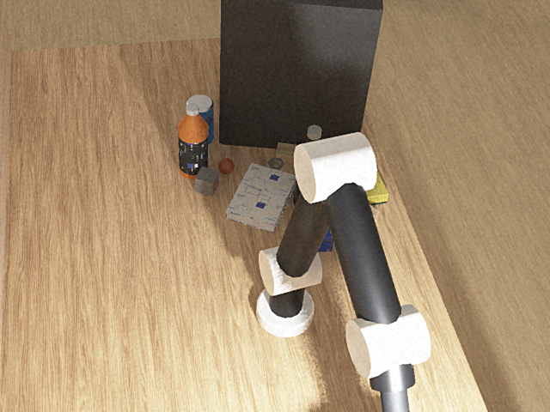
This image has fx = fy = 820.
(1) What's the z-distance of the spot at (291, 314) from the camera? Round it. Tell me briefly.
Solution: About 168 centimetres.
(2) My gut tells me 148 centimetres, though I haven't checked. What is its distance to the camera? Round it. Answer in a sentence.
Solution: It's 168 centimetres away.
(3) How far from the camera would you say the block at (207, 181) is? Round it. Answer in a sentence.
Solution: The block at (207, 181) sits about 192 centimetres away.
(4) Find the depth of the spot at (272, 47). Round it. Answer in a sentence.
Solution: The spot at (272, 47) sits about 185 centimetres away.
